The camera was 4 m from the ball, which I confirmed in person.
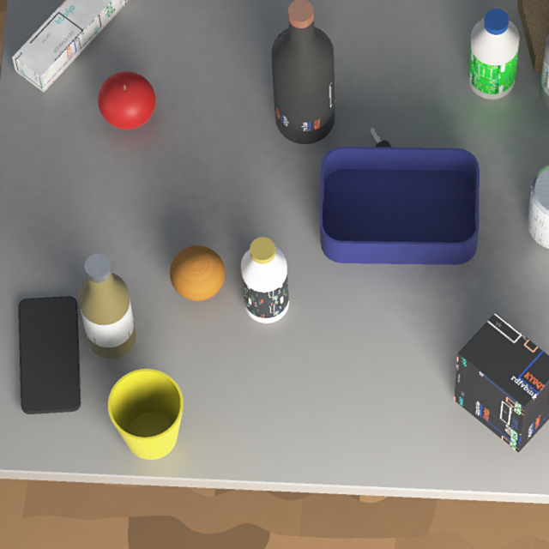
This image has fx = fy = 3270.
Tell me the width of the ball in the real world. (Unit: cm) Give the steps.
Depth ≈ 400.0 cm (your figure)
Edge pixels: (177, 253), (216, 292)
Apparent size = √((216 − 177)² + (292 − 253)²) = 55 px
Real size = depth × apparent size / focal length = 400.0 × 55 / 3270 = 6.7 cm
